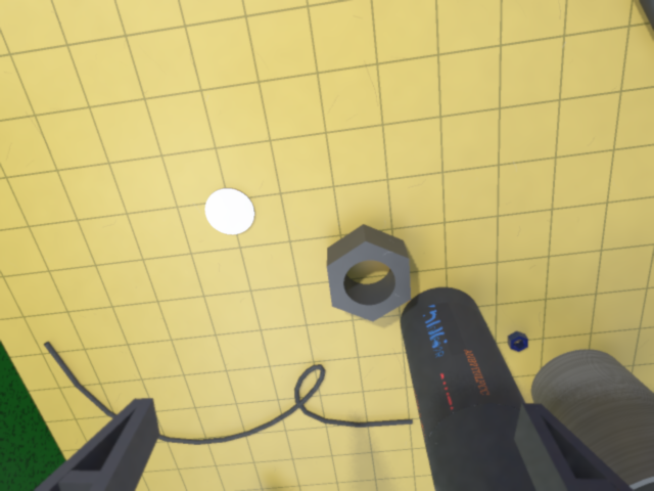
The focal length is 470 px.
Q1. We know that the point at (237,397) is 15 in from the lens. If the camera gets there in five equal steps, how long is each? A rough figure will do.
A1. 3 in

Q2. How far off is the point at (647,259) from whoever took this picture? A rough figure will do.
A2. 13 in

